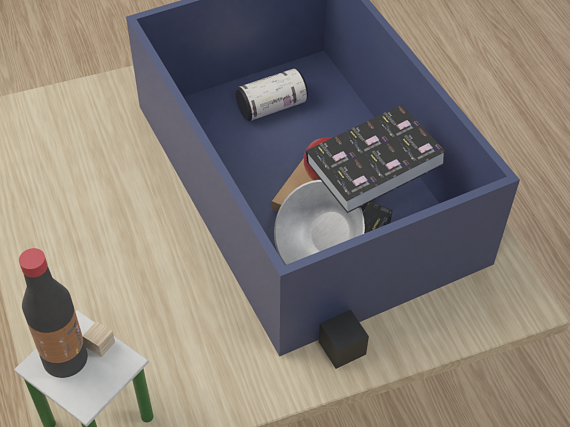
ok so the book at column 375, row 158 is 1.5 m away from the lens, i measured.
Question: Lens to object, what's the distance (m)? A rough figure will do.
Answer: 1.5 m

